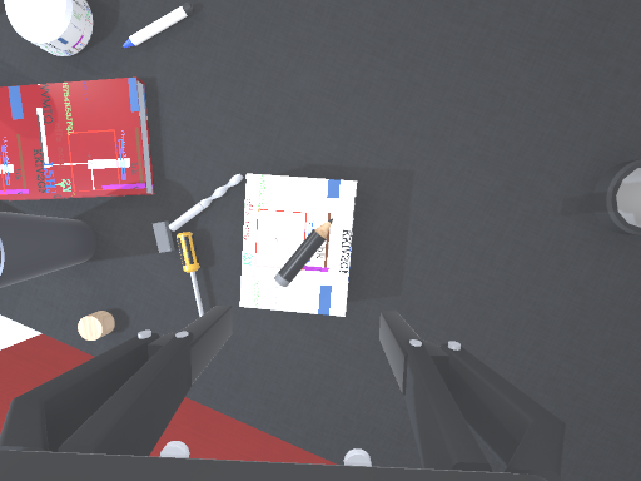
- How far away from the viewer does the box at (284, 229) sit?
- approx. 30.4 cm
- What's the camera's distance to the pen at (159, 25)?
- approx. 33.4 cm
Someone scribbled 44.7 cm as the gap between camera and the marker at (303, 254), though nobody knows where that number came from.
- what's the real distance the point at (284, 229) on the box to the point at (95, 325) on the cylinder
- approx. 29.9 cm
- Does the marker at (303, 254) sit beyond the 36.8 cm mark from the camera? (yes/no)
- no
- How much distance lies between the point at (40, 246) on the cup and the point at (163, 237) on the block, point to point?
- approx. 11.7 cm
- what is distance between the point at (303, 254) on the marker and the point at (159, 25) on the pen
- approx. 34.1 cm
